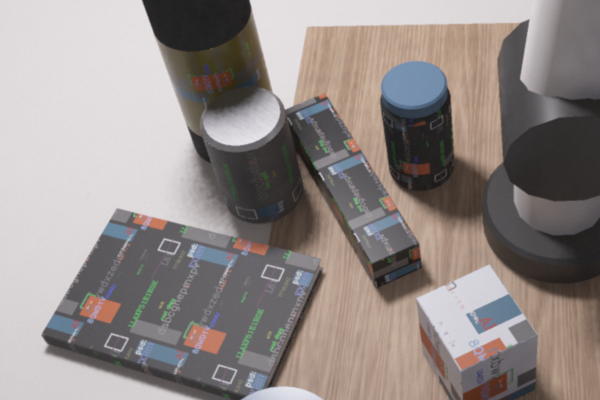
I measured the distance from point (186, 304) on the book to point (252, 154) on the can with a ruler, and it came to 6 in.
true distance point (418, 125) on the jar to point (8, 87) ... 20 in
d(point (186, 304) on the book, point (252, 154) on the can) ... 6 in
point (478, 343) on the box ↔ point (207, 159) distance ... 16 in
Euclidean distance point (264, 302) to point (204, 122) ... 7 in
